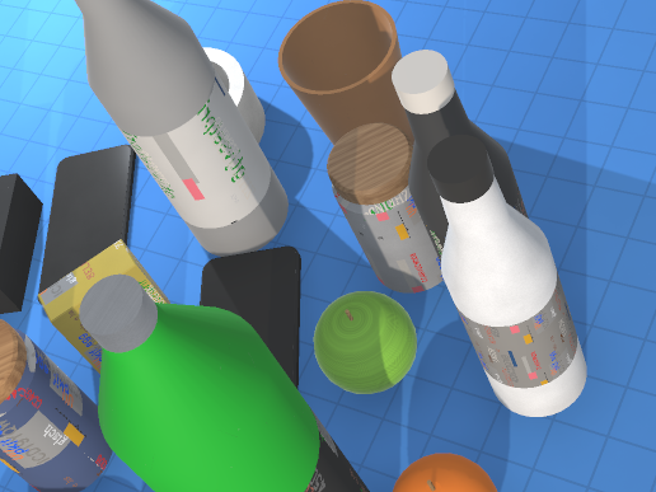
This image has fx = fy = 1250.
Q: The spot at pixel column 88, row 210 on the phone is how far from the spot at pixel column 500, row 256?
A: 43.3 centimetres
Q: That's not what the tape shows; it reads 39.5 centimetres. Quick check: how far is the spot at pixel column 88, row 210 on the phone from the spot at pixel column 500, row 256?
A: 39.5 centimetres
